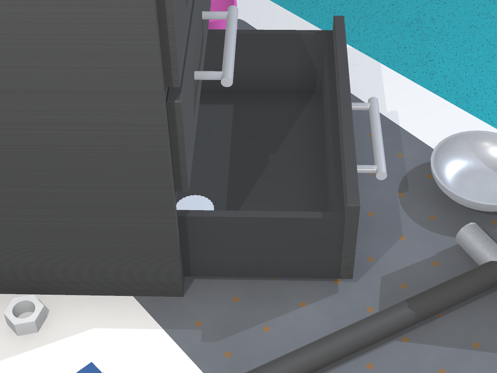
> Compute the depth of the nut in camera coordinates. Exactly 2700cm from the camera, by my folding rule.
2700cm can't be right. It looks like about 82.1cm.
